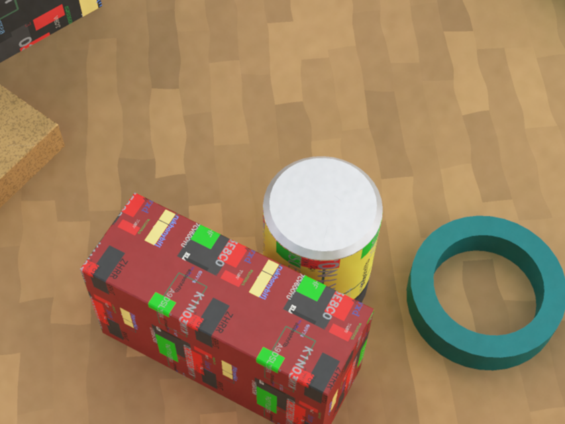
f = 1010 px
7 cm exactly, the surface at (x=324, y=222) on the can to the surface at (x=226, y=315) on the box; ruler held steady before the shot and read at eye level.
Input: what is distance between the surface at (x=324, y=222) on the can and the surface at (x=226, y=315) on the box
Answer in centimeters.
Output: 7 cm
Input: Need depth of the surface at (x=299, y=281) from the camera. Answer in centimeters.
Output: Approximately 51.5 cm
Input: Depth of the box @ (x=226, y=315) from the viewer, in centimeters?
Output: Approximately 50.5 cm
